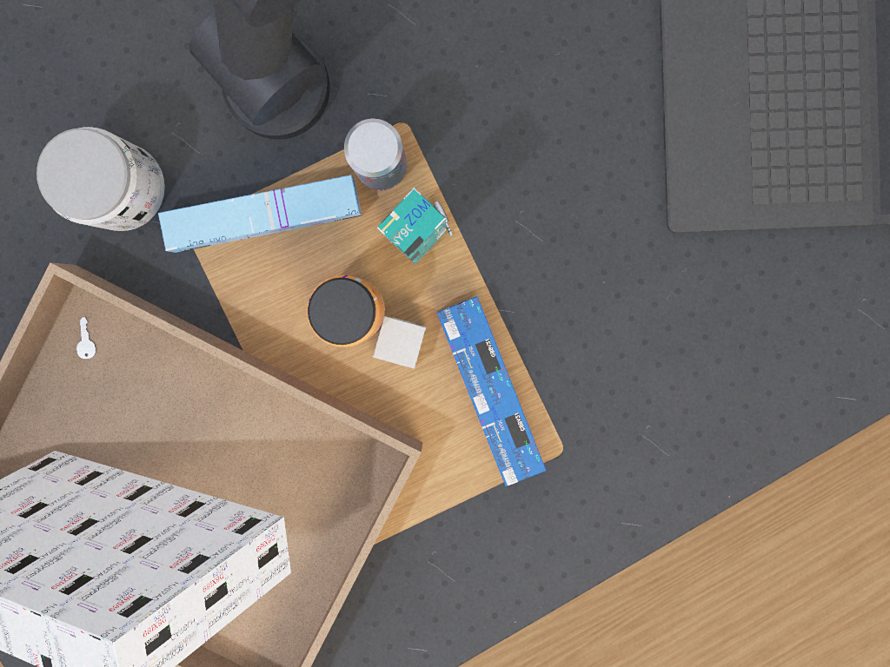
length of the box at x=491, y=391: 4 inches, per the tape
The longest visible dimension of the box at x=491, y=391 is 4 inches.
